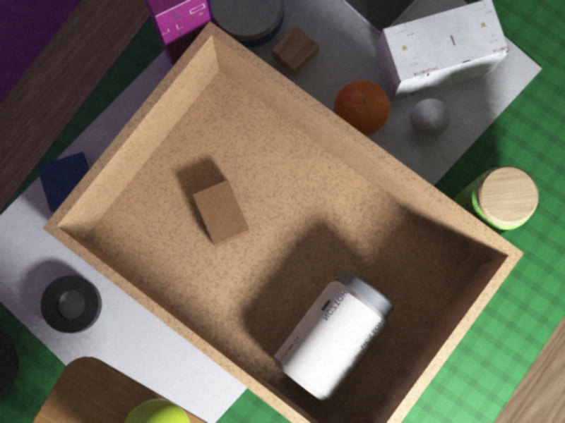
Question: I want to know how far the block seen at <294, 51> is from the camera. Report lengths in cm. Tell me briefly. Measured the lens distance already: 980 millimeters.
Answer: 98 centimeters from the camera.

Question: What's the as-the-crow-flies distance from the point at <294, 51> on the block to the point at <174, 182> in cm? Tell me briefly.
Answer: 19.6 centimeters

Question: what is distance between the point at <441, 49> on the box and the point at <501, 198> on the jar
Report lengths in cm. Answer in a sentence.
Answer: It comes to 18 centimeters.

